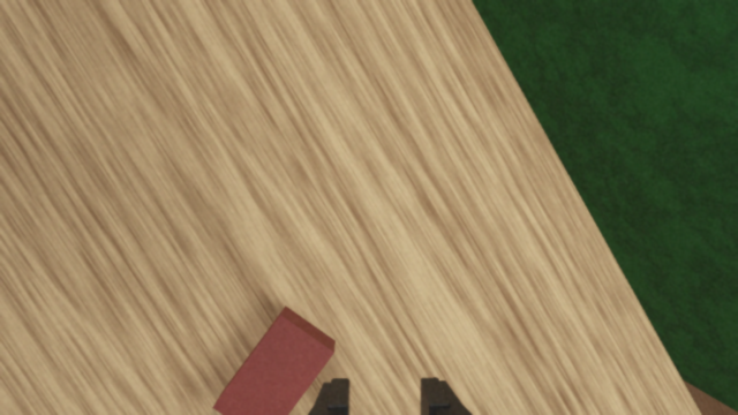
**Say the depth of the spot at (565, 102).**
800 mm.

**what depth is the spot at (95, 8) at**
248 mm.

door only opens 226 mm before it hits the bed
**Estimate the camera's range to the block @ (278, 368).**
246 mm.

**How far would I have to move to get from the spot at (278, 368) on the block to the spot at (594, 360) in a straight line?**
194 mm.

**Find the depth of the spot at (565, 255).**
270 mm.

